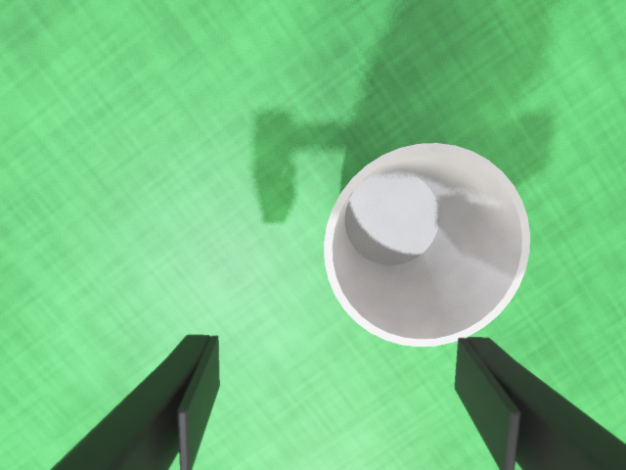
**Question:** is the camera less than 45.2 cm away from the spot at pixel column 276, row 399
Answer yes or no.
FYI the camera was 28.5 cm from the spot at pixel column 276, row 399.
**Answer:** yes

